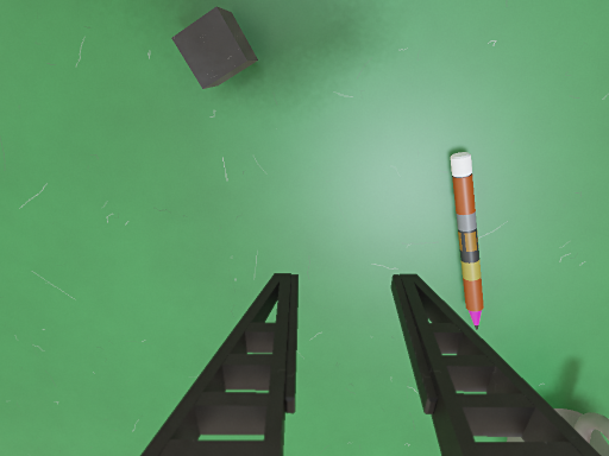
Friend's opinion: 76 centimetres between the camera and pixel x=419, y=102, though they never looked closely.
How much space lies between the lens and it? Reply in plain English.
Its depth is about 23.5 centimetres.
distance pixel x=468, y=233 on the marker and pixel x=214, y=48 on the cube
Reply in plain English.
Straight line: 17.8 centimetres.
